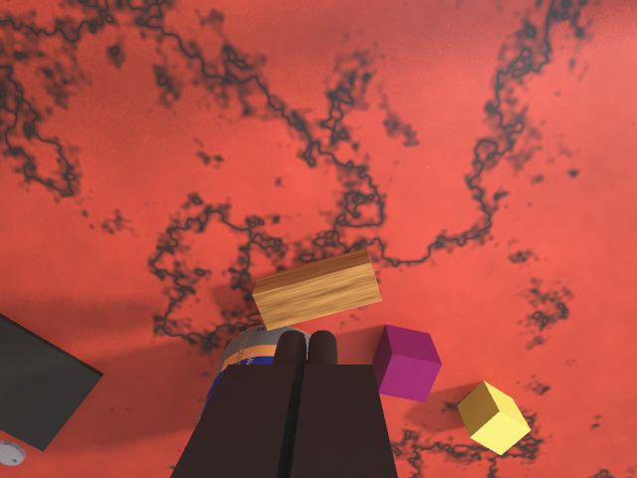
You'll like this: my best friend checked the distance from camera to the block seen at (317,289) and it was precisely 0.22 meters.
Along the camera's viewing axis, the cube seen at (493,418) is 0.25 meters out.
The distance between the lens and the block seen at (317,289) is 0.22 meters.
